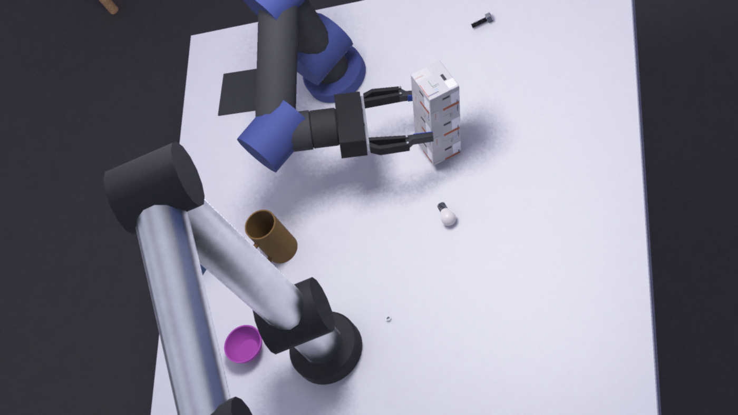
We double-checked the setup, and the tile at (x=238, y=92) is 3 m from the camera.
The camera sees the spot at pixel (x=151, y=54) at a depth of 3.93 m.
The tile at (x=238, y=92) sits 3 m from the camera.
